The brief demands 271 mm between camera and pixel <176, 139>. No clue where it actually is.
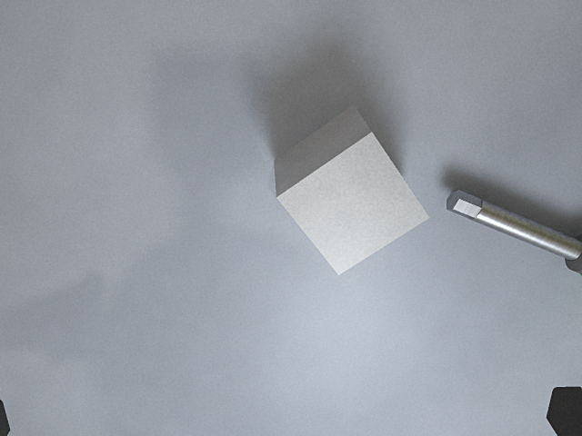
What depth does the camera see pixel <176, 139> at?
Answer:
190 mm
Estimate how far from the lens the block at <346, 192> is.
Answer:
165 mm
